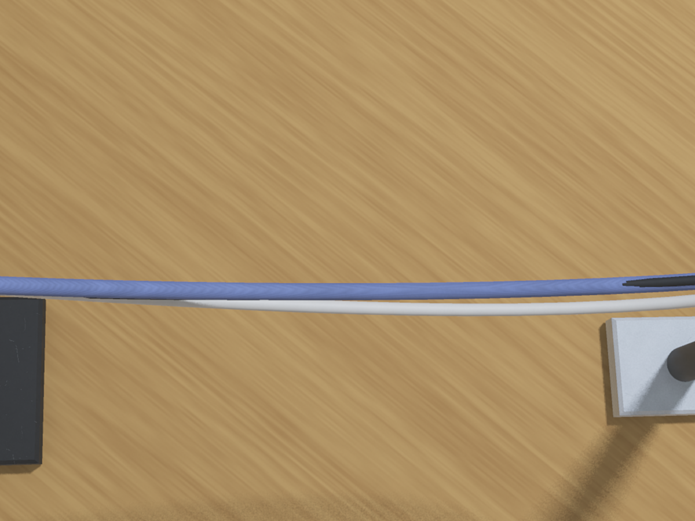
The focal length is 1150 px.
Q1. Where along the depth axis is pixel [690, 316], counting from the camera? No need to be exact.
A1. ~27 in

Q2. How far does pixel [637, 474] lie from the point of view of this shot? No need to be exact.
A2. ~26 in

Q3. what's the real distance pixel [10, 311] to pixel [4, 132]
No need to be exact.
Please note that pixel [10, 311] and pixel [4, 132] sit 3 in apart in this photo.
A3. 3 in

